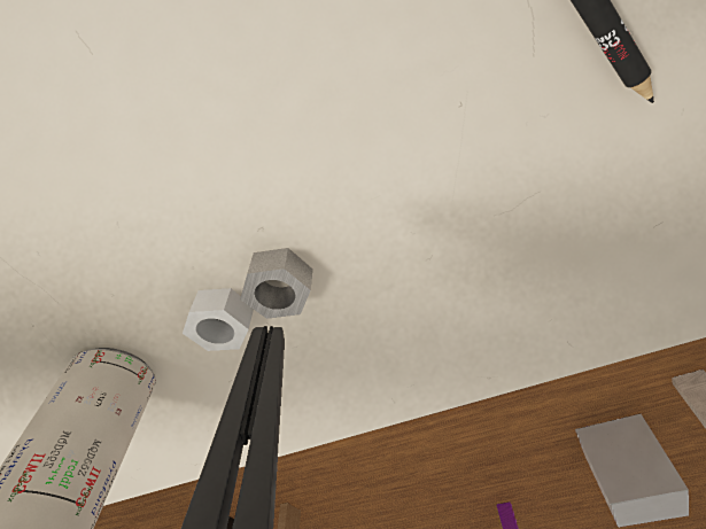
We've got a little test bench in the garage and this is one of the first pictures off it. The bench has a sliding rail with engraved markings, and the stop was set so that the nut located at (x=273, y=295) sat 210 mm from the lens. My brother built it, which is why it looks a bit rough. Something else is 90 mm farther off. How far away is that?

300 mm

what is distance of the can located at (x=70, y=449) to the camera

~197 mm

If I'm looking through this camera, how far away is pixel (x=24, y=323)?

~231 mm

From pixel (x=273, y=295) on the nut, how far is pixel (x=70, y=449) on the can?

~126 mm

